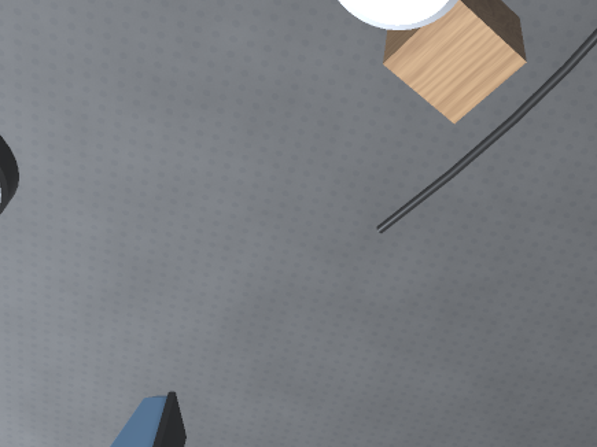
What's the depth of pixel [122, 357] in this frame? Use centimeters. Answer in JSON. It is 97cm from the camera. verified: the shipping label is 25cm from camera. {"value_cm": 97}
